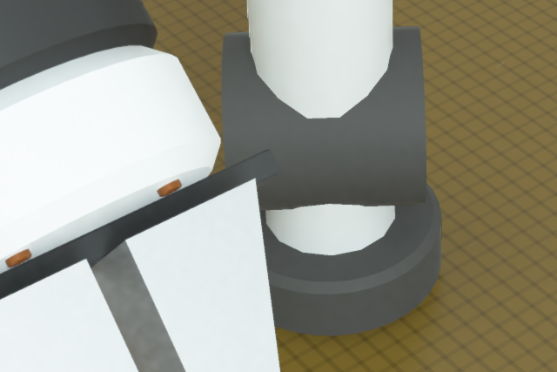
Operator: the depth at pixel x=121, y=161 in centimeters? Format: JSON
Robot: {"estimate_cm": 30}
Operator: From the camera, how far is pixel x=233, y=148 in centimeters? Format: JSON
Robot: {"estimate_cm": 71.9}
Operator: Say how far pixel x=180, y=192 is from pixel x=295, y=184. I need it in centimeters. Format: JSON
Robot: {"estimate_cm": 38.9}
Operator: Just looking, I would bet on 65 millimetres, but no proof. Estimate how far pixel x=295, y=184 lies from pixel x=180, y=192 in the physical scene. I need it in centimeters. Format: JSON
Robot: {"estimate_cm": 38.9}
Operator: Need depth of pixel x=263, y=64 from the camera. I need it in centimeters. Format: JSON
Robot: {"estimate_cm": 71.2}
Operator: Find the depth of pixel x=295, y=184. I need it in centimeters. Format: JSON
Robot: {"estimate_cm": 72.8}
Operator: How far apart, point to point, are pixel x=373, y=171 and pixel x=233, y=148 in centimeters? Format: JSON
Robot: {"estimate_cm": 6.3}
